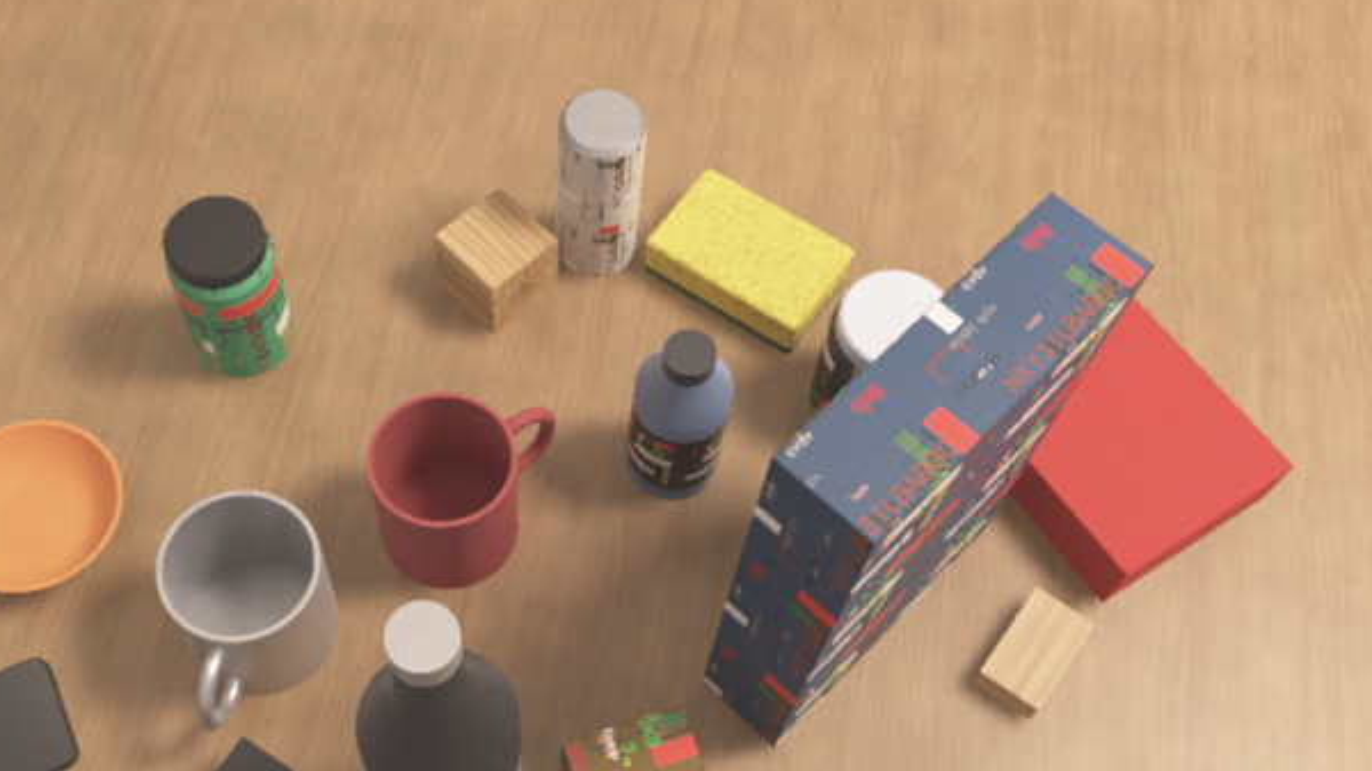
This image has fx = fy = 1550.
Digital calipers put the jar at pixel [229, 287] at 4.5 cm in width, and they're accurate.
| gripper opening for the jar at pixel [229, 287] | 4.5 cm |
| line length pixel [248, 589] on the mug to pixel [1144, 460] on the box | 40.1 cm |
